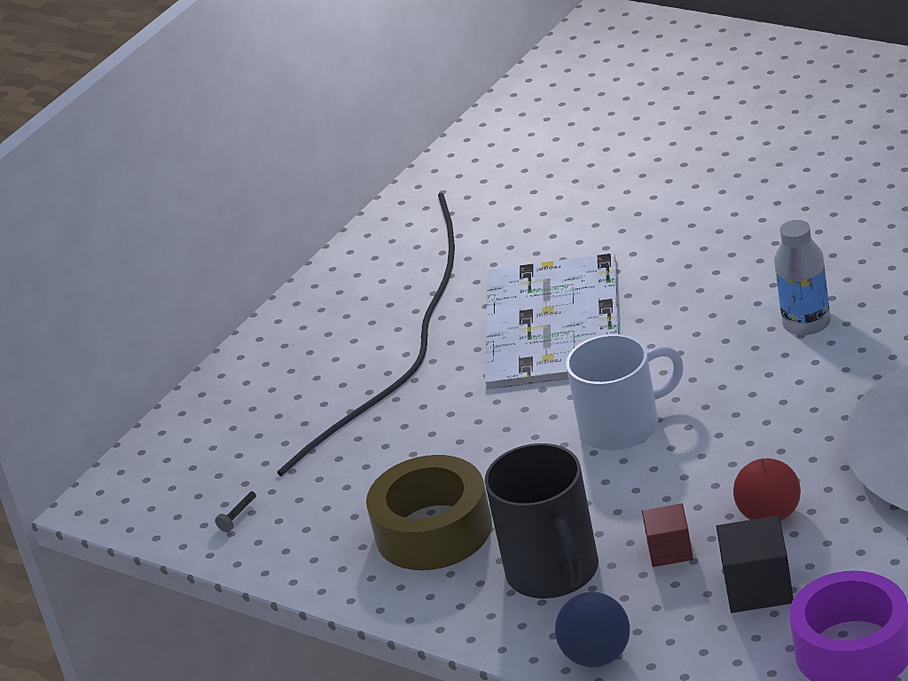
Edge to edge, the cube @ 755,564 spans 0.06 metres.
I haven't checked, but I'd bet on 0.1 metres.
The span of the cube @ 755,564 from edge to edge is 0.06 metres.
